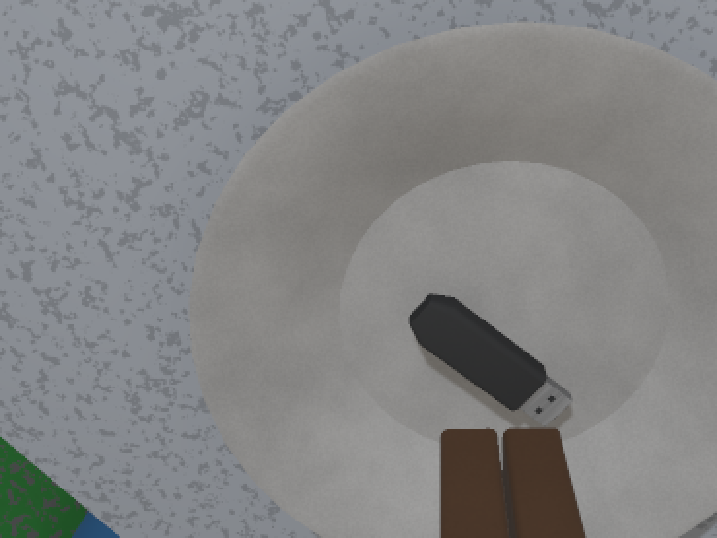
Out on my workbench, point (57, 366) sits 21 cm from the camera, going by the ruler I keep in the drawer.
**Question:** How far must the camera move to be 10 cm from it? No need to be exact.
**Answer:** 11 cm.

